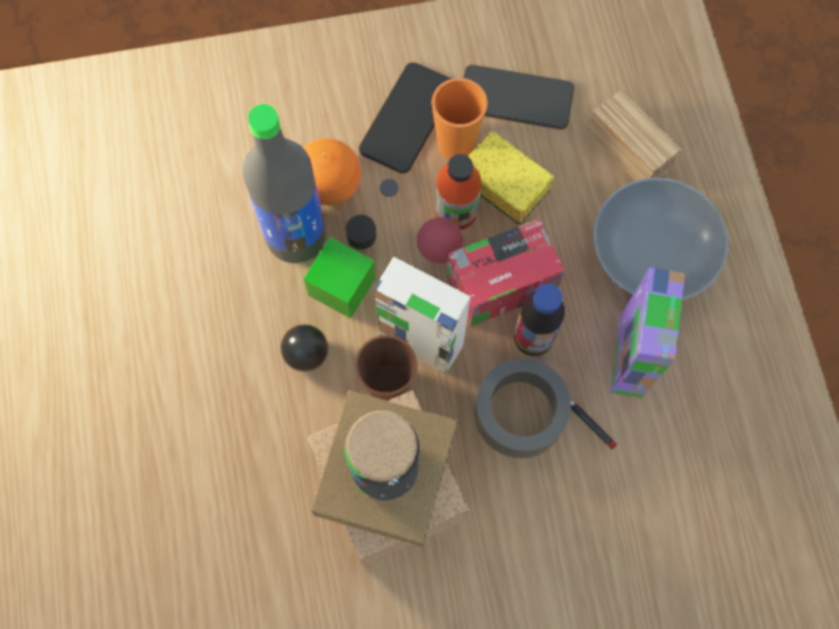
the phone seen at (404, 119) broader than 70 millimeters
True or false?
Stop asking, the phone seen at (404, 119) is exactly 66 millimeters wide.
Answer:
false
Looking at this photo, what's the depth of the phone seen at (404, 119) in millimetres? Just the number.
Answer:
1259
